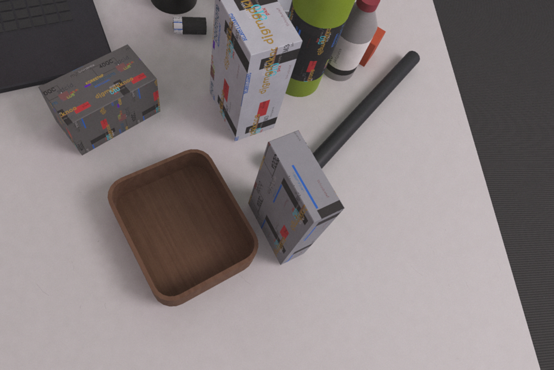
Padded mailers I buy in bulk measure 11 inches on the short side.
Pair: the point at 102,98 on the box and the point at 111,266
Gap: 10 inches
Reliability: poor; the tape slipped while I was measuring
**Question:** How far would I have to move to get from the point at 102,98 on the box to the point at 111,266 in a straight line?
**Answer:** 8.1 inches

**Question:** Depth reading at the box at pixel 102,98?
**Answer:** 21.4 inches

